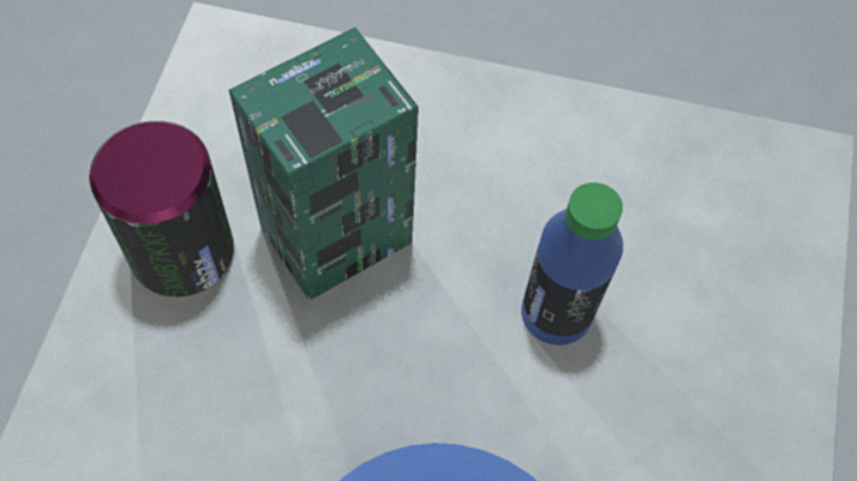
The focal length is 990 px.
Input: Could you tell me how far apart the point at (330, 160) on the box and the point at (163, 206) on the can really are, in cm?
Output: Close to 11 cm.
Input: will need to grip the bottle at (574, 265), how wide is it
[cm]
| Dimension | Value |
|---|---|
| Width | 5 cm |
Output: 5 cm
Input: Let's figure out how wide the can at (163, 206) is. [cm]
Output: 8 cm wide.
